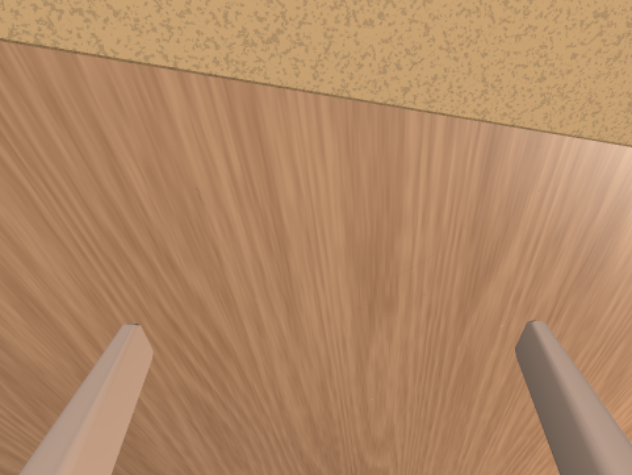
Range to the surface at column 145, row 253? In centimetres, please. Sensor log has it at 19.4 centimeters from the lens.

19.4 centimeters

